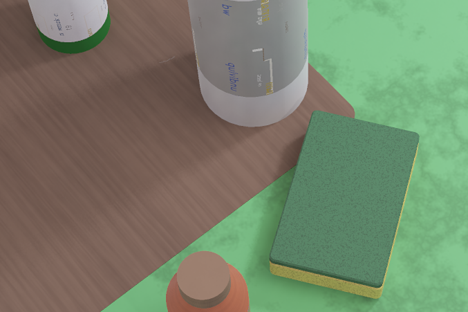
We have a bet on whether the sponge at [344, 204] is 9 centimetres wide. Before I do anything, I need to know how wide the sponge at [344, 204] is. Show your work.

Distance: about 86.2 cm
Edges: (289, 189), (400, 217)
Span in the image = sqrt((400 - 289)^2 + (217 - 189)^2) = 114 px
Focal length: about 1330 px
Physical span = distance * span in the image / focal length = 86.2 * 114 / 1330 = 7.4 cm
